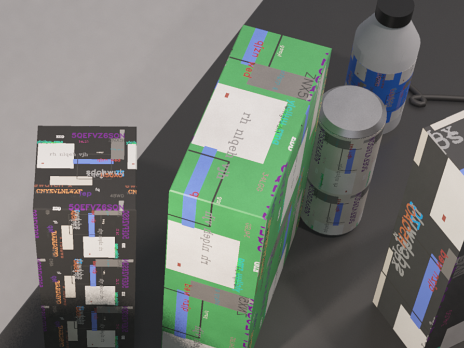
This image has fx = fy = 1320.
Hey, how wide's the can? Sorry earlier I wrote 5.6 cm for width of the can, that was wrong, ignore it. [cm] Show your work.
Distance ~ 102.8 cm
Edge pixels: (312, 155), (374, 166)
Size in the image = sqrt((374 - 312)**2 + (166 - 155)**2) = 63 px
Physical size = distance * size in the image / focal length = 102.8 * 63 / 1320 = 4.9 cm
